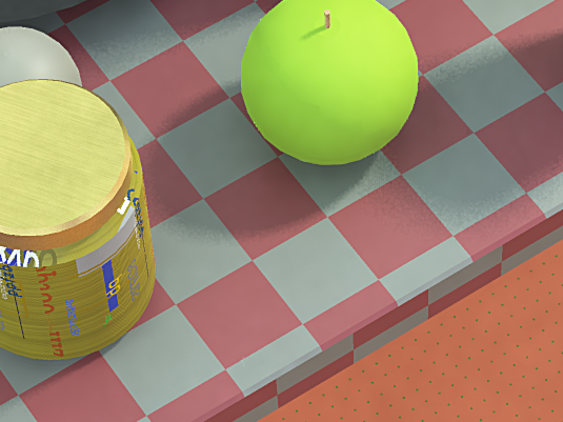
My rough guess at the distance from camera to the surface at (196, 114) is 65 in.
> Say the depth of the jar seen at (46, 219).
43.5 in
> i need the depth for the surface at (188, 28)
50.5 in
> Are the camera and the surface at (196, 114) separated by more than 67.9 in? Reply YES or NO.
NO
